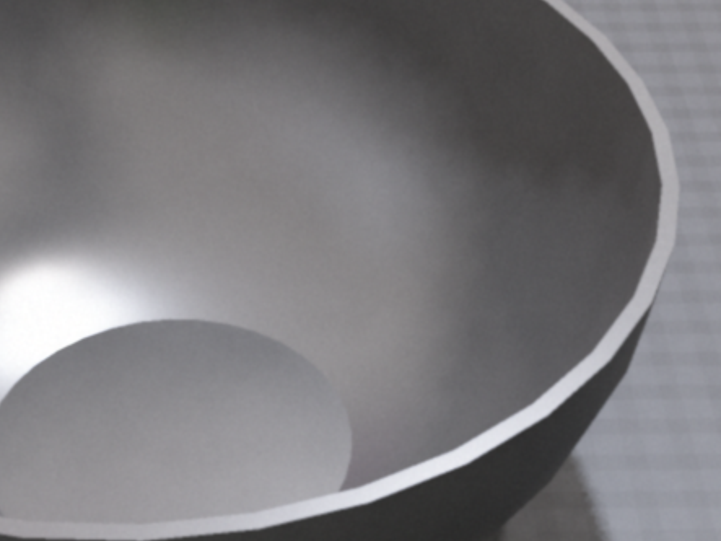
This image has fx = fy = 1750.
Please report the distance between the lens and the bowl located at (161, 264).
39.6cm or so.
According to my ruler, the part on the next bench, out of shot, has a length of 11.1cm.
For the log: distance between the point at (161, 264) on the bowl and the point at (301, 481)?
I'd say 7.1cm.
